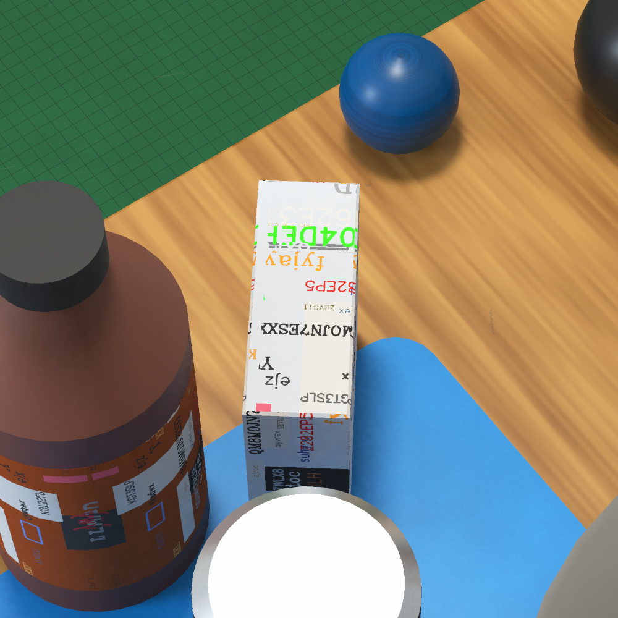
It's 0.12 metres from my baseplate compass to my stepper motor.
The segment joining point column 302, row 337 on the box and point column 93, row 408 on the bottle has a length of 0.07 metres.
